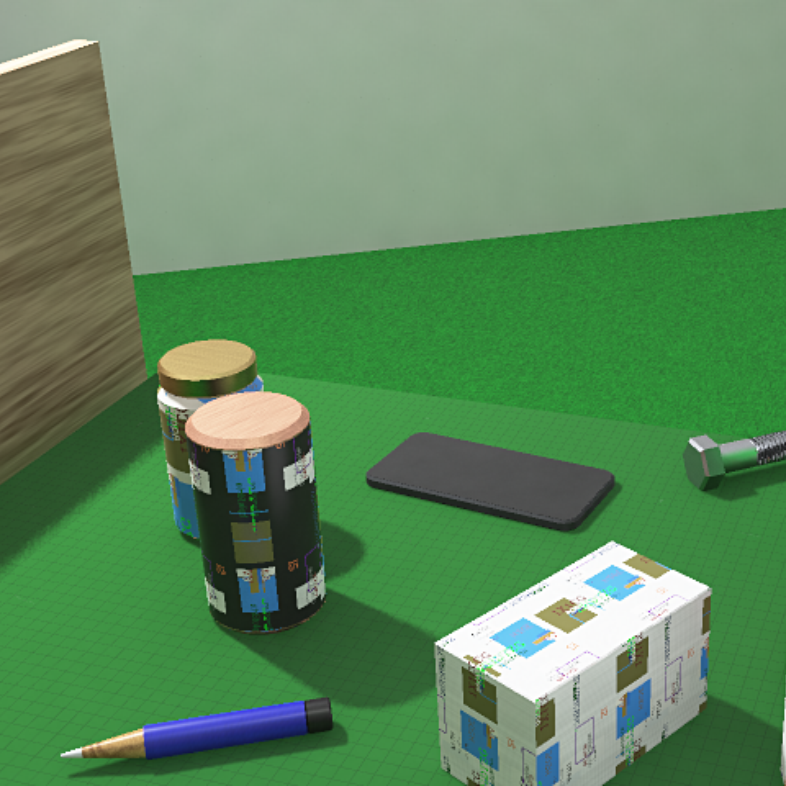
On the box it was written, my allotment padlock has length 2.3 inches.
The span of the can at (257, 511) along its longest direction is 5.2 inches.
